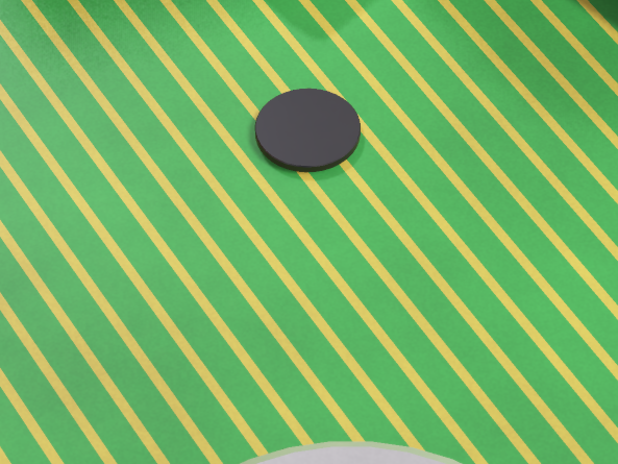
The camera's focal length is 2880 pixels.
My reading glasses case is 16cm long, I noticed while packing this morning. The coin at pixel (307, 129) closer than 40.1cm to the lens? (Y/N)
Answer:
N
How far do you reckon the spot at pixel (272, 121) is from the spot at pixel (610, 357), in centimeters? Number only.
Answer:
9
